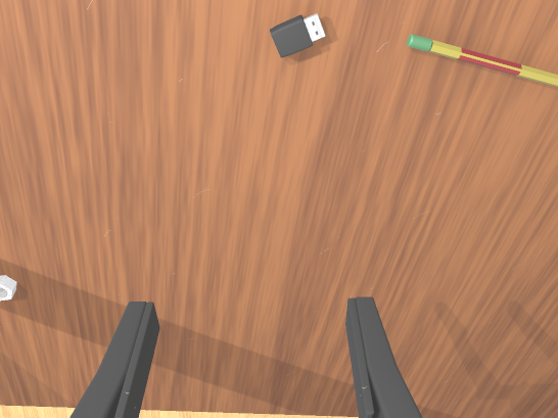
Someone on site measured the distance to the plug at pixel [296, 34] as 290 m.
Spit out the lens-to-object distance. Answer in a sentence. Roughly 290 millimetres. The 290 m figure must have the wrong number or unit.
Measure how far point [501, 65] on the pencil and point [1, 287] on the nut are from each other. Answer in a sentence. I get 417 millimetres.
